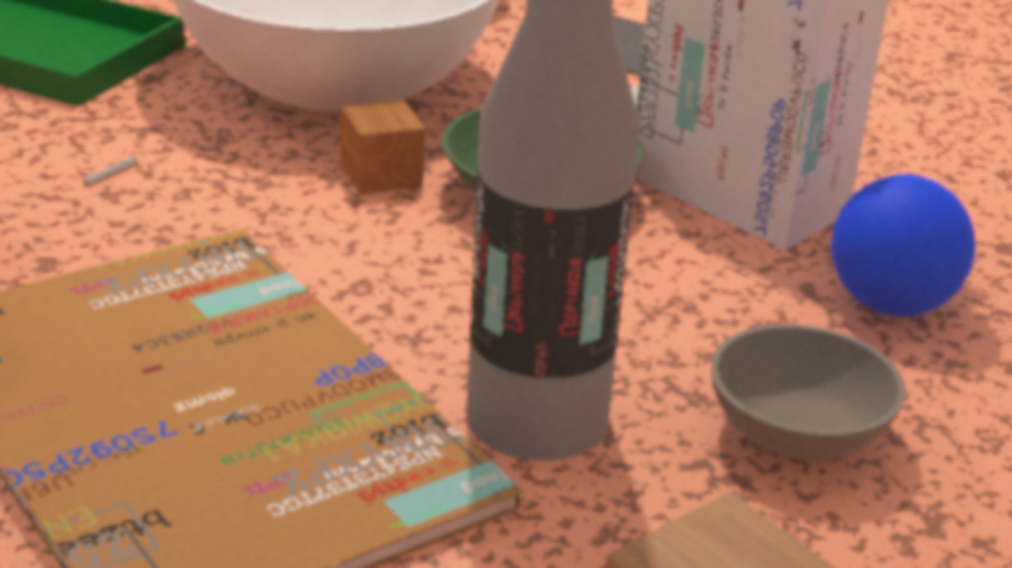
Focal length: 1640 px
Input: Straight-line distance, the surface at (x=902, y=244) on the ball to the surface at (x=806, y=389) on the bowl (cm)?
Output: Just about 8.4 cm.
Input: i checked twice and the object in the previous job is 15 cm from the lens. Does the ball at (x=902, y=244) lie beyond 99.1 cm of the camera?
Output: no
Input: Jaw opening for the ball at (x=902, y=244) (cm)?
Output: It measures about 6.4 cm.
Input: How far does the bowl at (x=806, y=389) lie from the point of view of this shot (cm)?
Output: Its depth is about 70.8 cm.
